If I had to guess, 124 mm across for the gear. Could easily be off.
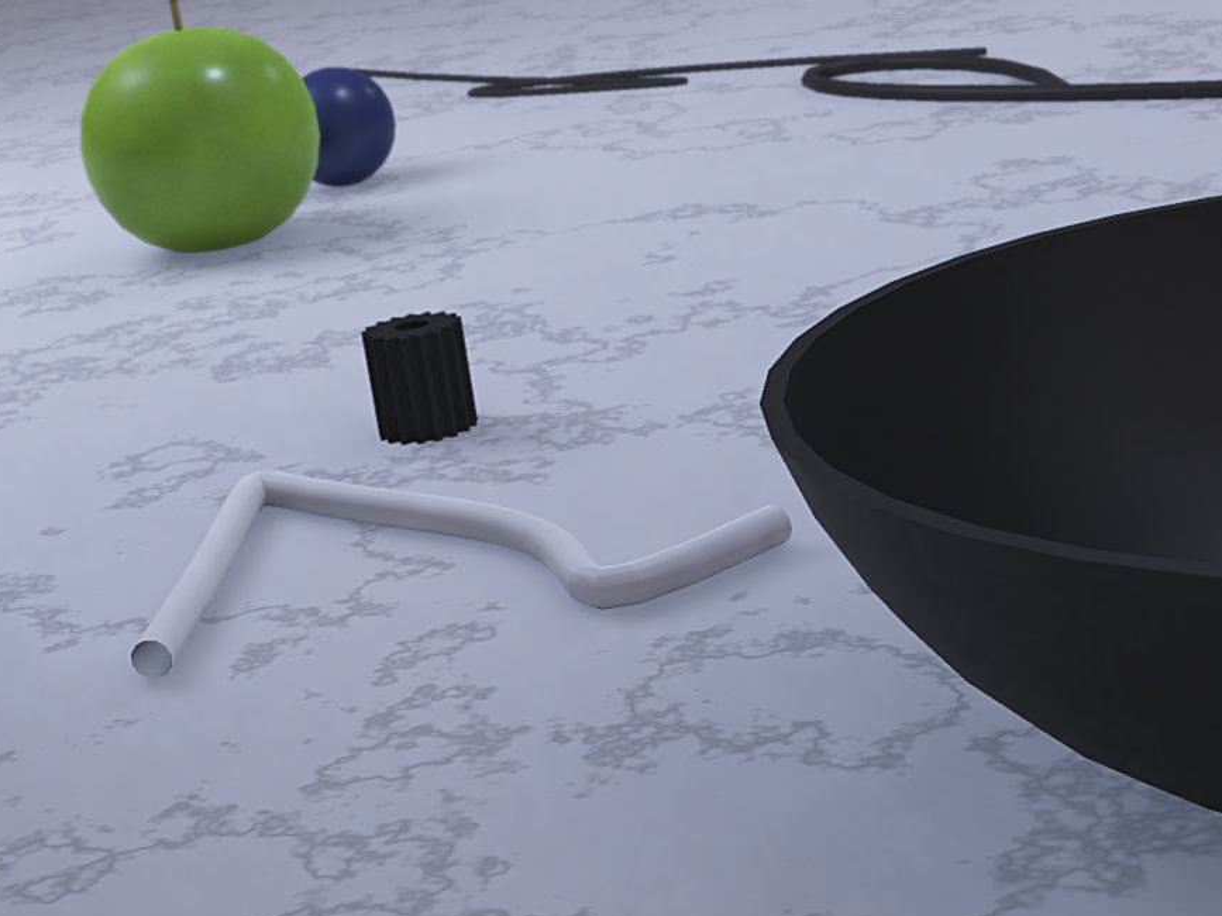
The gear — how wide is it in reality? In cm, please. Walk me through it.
Depth ≈ 48.0 cm
Opposite edges: (371, 386), (468, 369)
Apparent span = √((468 - 371)² + (386 - 369)²) = 98 px
Focal length ≈ 2300 px
True span = depth × apparent span / focal length = 48.0 × 98 / 2300 = 2.0 cm
